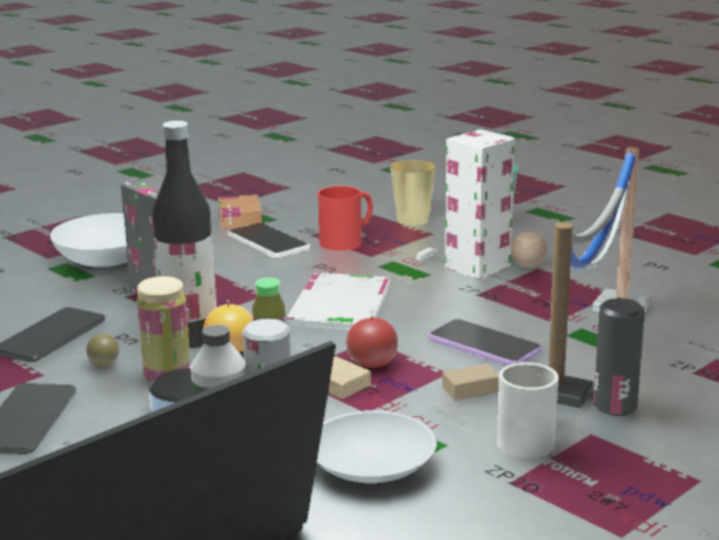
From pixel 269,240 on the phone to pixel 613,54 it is 173.3 centimeters.
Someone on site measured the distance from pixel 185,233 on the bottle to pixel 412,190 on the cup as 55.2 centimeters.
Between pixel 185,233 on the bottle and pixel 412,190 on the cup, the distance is 55.2 centimeters.
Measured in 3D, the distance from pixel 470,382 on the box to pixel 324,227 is 53.6 centimeters.
